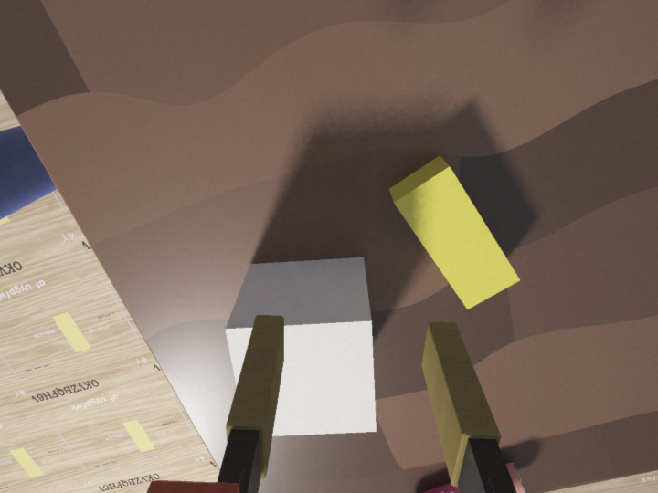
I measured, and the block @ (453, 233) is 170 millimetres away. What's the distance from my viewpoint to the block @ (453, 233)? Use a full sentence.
The z-distance from the camera to the block @ (453, 233) is 170 millimetres.
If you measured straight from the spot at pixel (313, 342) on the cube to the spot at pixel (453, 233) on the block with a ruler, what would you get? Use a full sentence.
A string stretched from the spot at pixel (313, 342) on the cube to the spot at pixel (453, 233) on the block would measure 65 millimetres.
